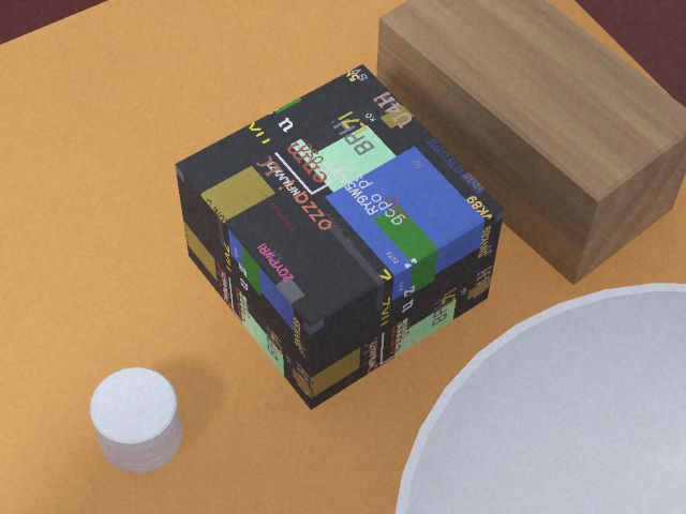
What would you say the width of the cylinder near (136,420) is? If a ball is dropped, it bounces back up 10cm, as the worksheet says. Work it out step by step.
Distance ~ 41.2 cm
Edges: (94, 428), (178, 412)
Size in pixels = sqrt((178 - 94)**2 + (428 - 412)**2) = 86 px
Focal length ~ 1310 px
Actual size = distance * size in pixels / focal length = 41.2 * 86 / 1310 = 2.7 cm
